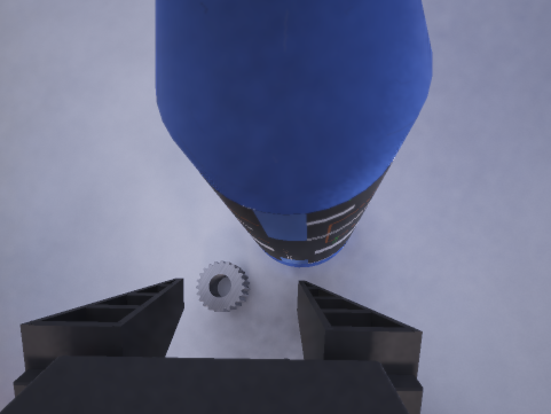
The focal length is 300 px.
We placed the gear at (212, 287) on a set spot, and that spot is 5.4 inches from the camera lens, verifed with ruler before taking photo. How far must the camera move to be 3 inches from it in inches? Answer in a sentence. It works out to 2.4 inches.
